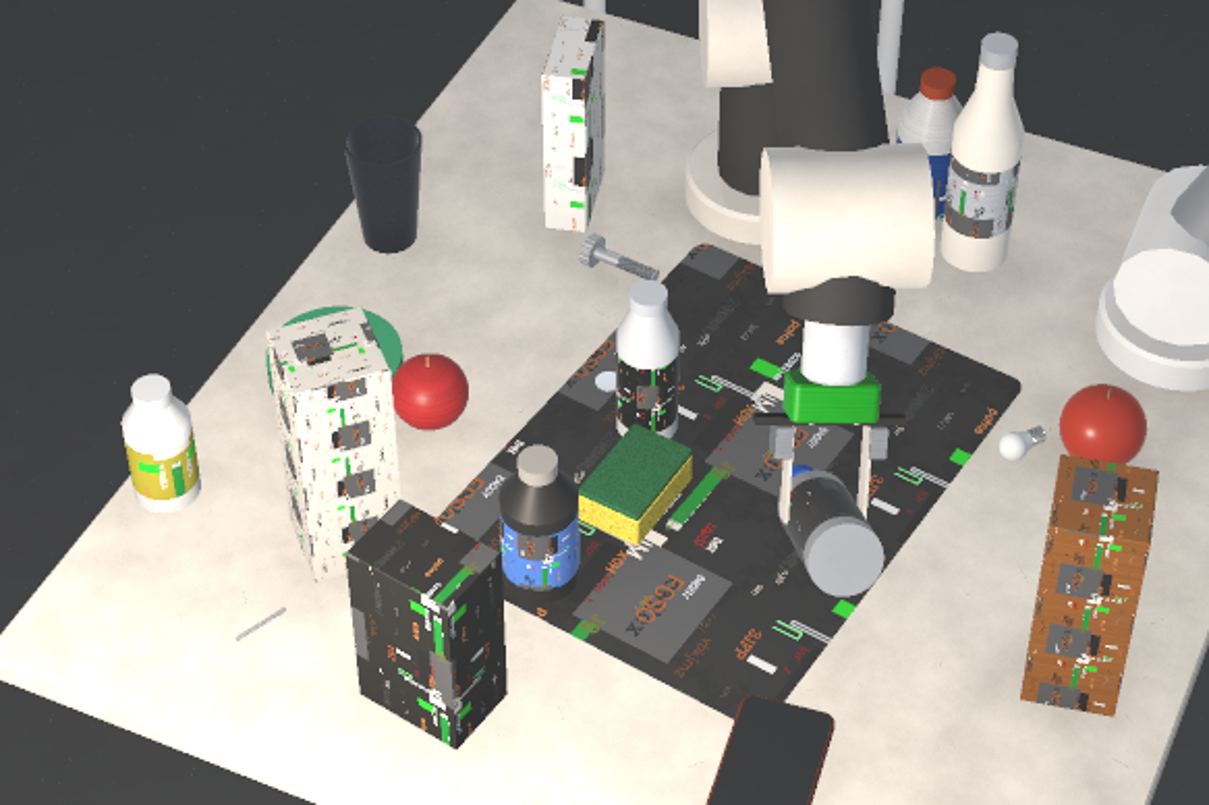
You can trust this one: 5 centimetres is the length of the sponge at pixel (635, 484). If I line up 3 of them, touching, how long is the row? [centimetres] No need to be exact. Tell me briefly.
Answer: It works out to 15 centimetres.
